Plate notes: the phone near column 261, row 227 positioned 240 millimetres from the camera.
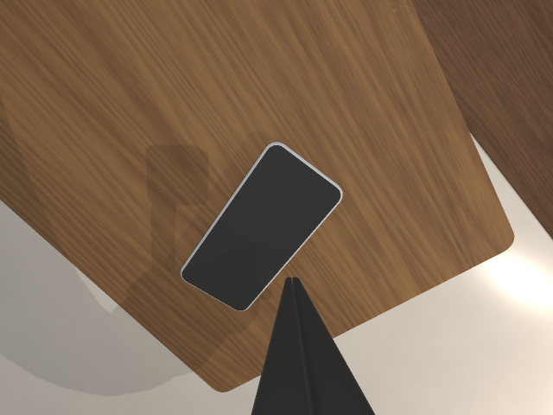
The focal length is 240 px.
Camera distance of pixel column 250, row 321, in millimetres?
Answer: 291
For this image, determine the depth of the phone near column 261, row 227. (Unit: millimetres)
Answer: 240
